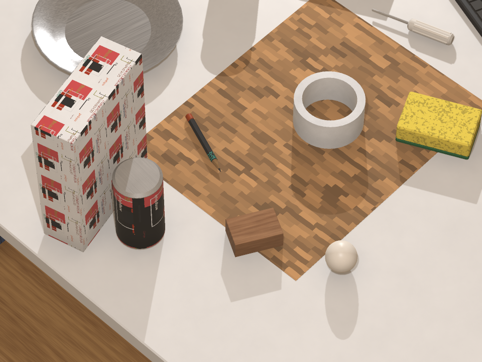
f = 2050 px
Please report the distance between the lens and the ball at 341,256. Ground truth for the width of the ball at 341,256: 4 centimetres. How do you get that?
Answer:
True span = 4.0 cm (given)
Edge pixels: (325, 256), (357, 256)
Span in the image = 357 − 325 = 32 px
Depth = focal length × true span / span in the image = 2050 × 4.0 / 32 = 256.2 cm
